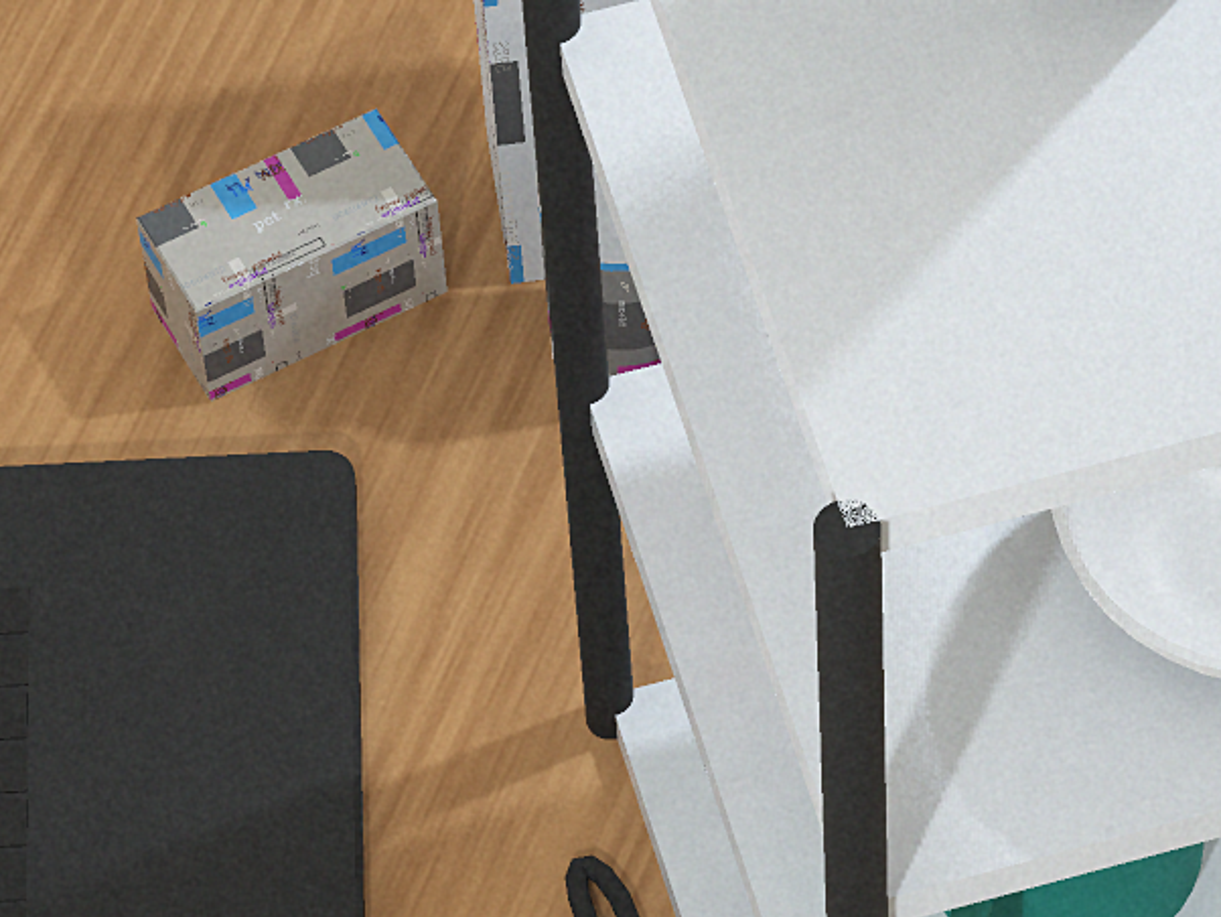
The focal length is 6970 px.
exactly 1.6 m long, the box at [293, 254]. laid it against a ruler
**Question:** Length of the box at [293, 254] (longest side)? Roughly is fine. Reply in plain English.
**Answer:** I think there's been a mix-up: it looks like 0.1 m, not 1.6 m.

